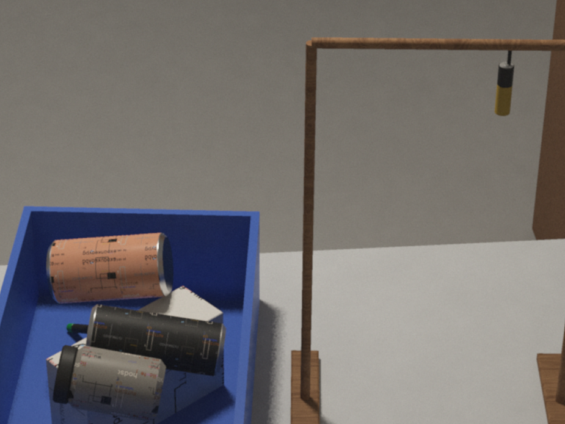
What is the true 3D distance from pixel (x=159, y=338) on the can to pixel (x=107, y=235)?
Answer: 0.26 m.
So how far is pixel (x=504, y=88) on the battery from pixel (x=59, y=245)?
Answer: 0.5 m.
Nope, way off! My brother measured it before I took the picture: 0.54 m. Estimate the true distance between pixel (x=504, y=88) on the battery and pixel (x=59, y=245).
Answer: 0.54 m.
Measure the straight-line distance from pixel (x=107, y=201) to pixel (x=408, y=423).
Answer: 1.87 m.
